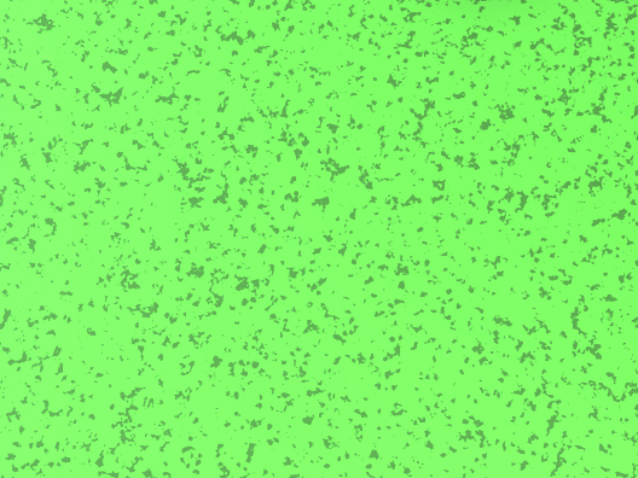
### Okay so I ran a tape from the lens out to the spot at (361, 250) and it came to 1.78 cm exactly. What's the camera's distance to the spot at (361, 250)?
I think there's been a mix-up: it looks like 1.78 m, not 1.78 cm.

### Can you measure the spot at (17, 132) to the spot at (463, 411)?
0.37 m

